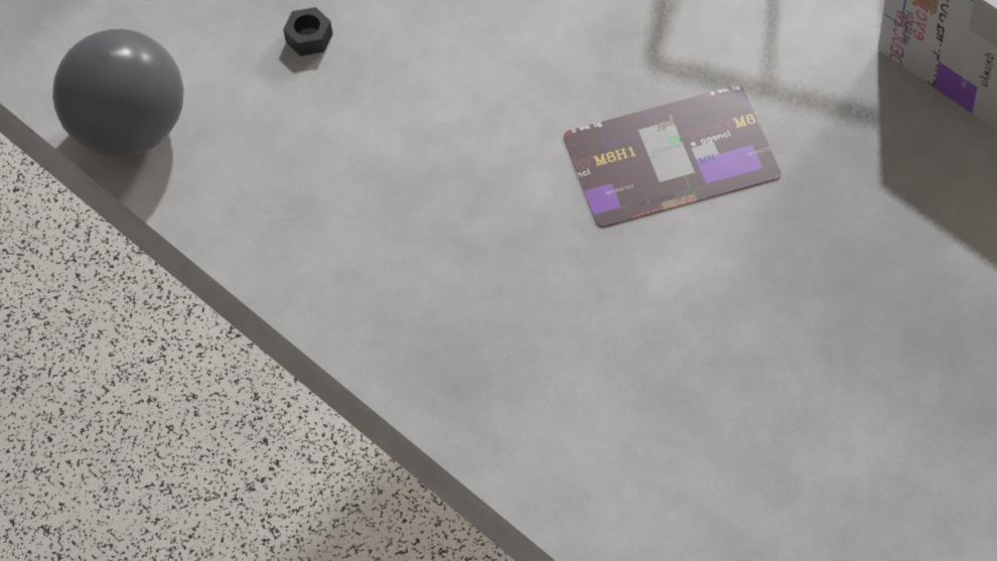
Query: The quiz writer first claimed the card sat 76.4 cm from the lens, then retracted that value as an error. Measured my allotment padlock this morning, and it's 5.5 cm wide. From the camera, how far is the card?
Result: 100.9 cm
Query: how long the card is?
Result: 8.5 cm
